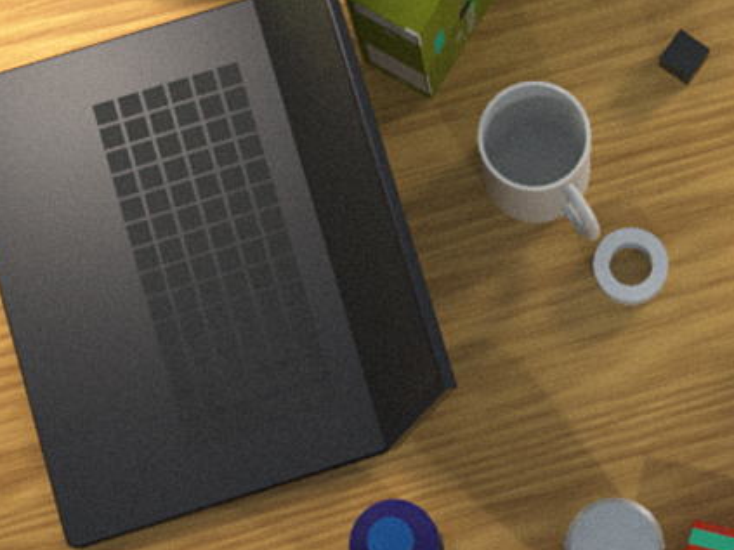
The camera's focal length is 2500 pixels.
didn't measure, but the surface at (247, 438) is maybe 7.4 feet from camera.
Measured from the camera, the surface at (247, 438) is 5.9 feet away.
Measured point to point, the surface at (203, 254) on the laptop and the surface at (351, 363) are 0.4 feet apart.
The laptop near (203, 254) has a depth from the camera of 6 feet.
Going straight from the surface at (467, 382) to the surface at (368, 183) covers 0.7 feet.
